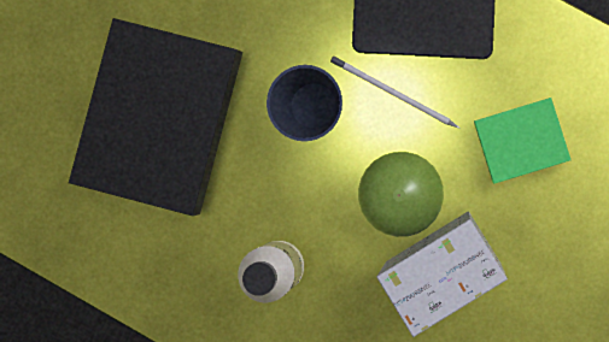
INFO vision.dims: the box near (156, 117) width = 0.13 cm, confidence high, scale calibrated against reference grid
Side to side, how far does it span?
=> About 0.13 m, going by the photo. Is 0.13 cm a typo?
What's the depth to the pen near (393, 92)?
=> Approx. 1.24 m.
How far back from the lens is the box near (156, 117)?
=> Approx. 1.23 m.
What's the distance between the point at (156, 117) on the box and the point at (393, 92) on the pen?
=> Approx. 0.24 m.
